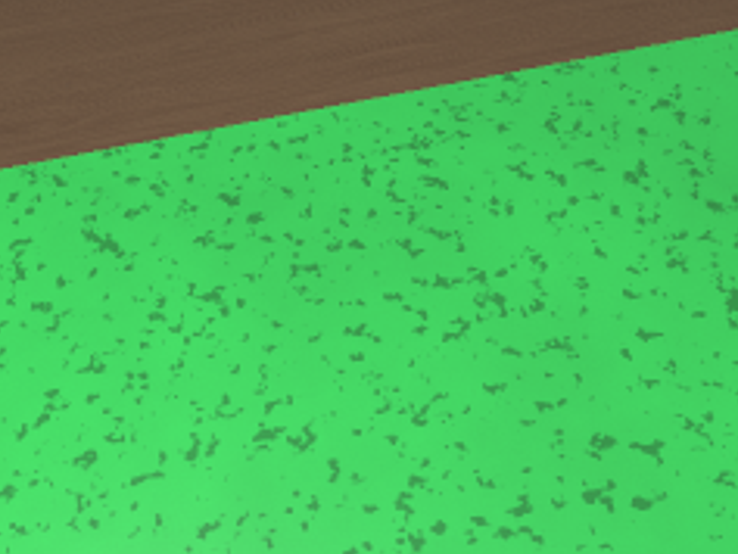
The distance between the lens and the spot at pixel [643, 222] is 0.26 meters.
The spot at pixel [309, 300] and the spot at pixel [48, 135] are 1.2 meters apart.
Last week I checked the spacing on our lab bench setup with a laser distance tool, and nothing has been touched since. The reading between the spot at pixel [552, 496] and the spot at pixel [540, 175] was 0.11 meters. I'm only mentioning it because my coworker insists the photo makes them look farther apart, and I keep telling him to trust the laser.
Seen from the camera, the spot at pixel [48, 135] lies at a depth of 1.35 meters.
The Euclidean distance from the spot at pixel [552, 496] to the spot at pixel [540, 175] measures 0.11 meters.
